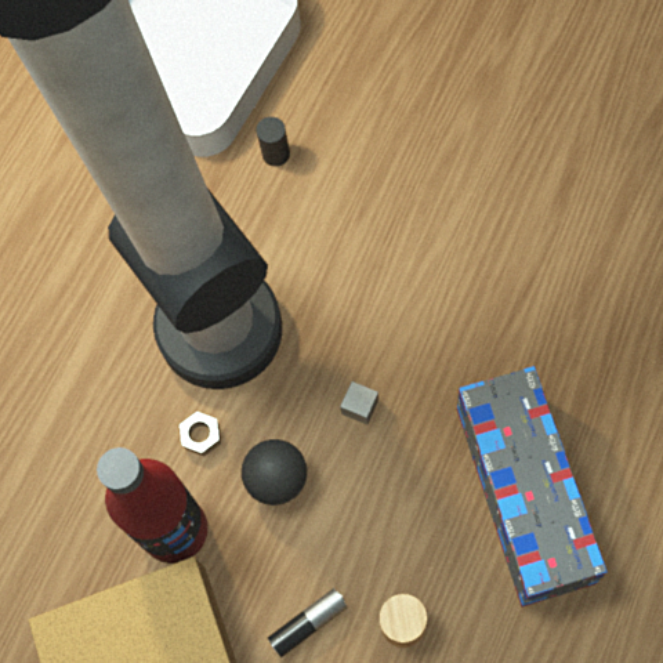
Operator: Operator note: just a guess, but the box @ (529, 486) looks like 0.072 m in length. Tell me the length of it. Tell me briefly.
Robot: Probably 0.19 m.
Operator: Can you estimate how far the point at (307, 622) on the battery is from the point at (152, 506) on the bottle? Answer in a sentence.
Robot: It's about 0.194 m.
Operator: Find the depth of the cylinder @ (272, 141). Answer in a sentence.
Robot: That's 1.211 m.
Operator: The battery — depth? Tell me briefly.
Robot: 1.093 m, roughly.
